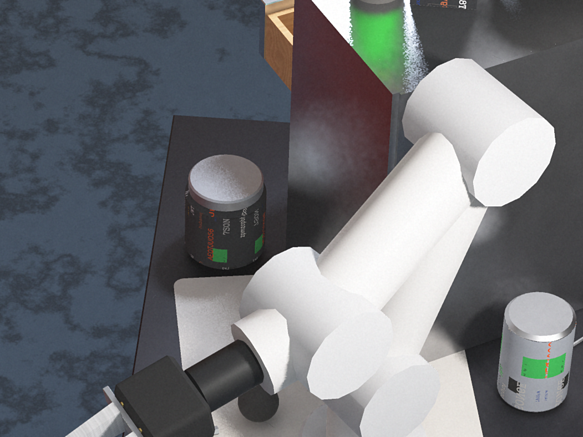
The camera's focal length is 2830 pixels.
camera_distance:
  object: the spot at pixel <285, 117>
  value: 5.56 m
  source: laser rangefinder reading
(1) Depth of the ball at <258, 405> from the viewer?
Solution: 3.67 m
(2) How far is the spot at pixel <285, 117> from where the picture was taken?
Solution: 5.56 m
